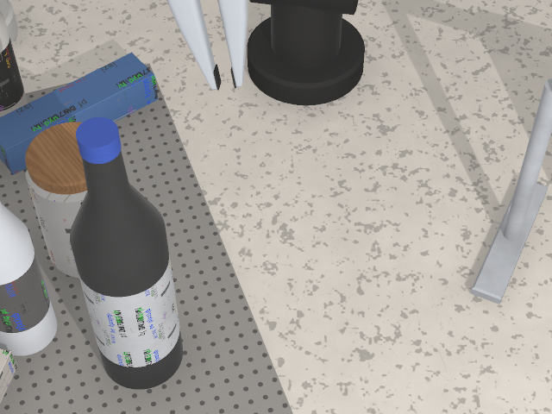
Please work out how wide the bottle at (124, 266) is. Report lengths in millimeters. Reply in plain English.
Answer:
The bottle at (124, 266): about 73 mm.
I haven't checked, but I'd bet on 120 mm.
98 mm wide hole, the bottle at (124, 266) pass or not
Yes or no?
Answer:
yes
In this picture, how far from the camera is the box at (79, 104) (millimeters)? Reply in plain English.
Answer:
About 1095 mm.
